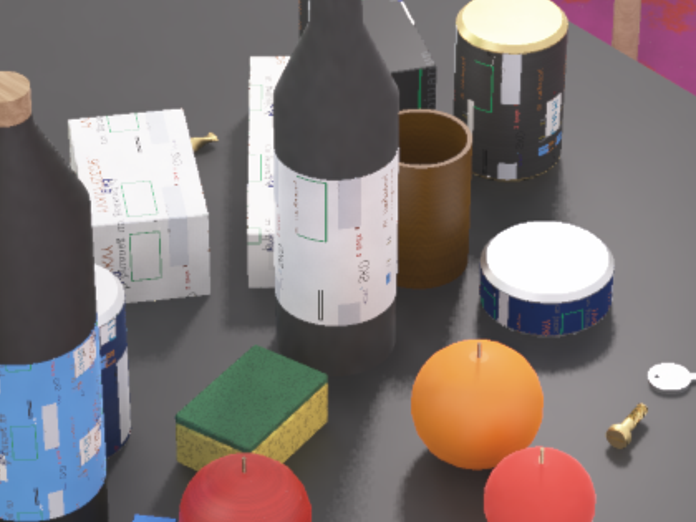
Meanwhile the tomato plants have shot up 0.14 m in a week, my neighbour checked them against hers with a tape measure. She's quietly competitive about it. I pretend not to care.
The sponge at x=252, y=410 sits 1.92 m from the camera.
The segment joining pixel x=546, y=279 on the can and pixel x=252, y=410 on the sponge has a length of 0.23 m.
